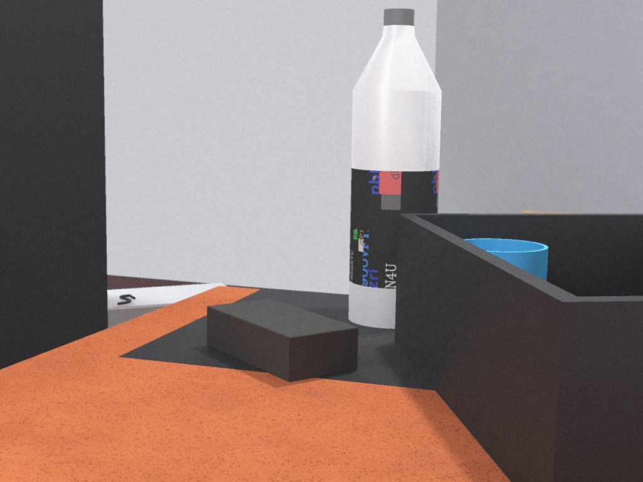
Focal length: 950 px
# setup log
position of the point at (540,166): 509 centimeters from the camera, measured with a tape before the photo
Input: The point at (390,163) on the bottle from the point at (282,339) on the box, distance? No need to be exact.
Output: 25 centimeters
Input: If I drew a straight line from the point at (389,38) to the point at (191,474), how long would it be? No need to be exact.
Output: 53 centimeters
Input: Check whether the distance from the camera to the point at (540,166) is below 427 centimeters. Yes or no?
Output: no
